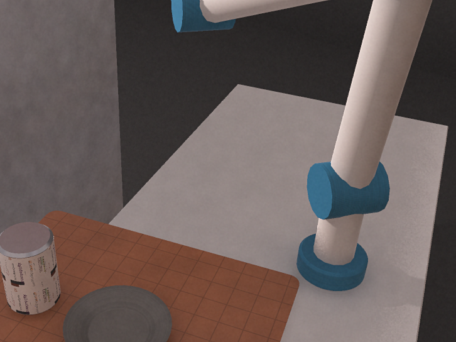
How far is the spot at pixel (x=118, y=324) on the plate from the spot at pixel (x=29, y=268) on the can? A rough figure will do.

About 6 in

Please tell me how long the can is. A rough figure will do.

About 5 in

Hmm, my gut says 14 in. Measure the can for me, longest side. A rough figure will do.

About 5 in

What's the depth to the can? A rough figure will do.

About 30 in

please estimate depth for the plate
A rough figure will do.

About 31 in

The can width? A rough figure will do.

About 3 in

